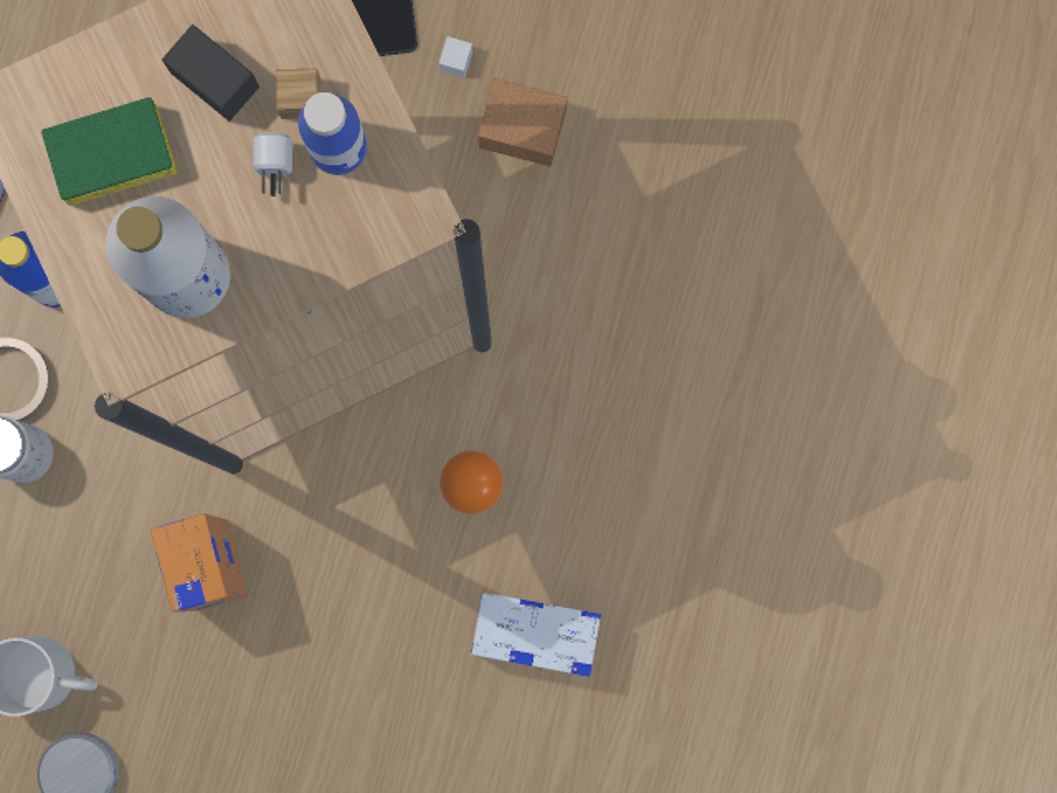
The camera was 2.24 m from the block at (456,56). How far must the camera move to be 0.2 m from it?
2.04 m
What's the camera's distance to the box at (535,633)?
about 2.14 m
